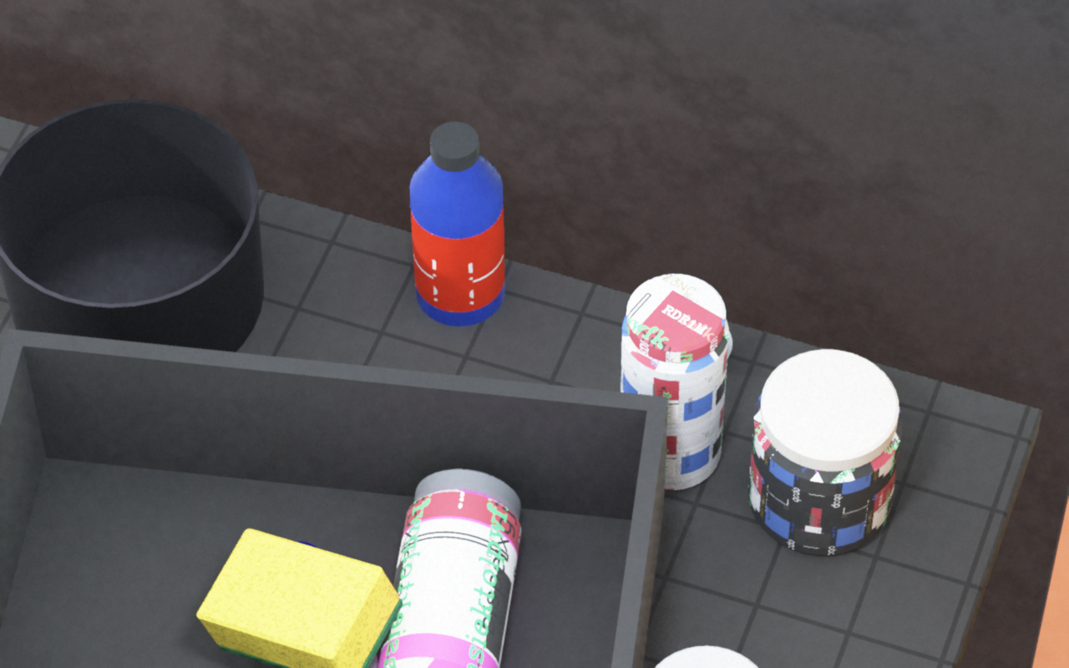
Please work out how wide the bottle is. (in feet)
0.2 ft.
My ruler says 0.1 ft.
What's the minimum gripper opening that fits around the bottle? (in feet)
0.1 ft.
